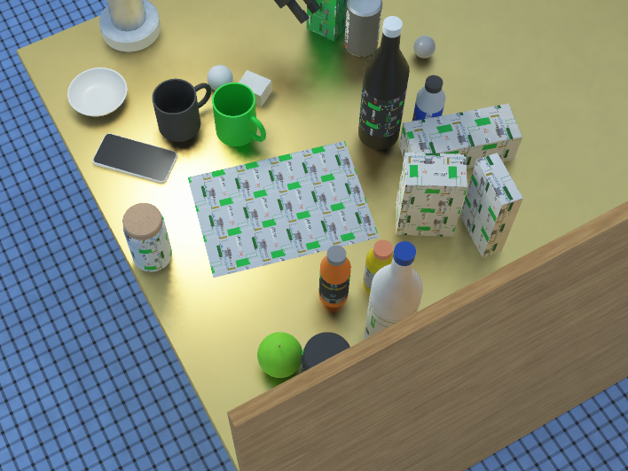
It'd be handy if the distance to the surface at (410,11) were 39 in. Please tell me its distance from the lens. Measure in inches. 74.8
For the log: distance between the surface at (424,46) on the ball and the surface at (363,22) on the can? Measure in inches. 5.3
